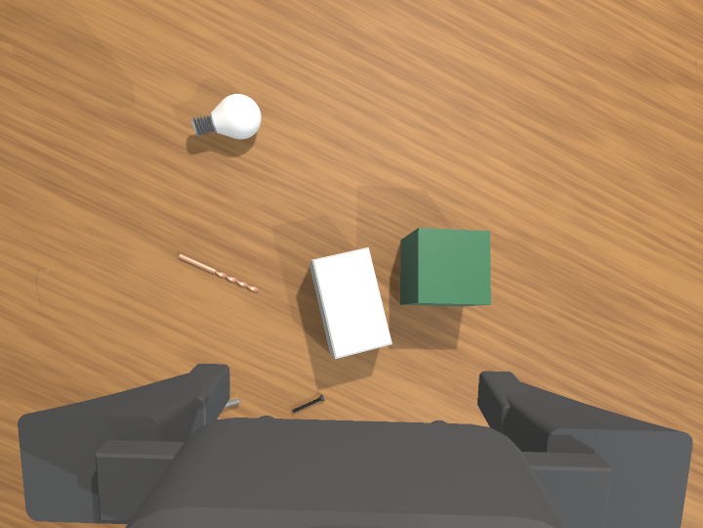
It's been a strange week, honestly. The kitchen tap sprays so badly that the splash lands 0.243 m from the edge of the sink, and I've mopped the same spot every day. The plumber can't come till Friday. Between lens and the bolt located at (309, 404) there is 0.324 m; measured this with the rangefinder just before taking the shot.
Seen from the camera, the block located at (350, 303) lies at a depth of 0.302 m.
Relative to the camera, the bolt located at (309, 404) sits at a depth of 0.324 m.
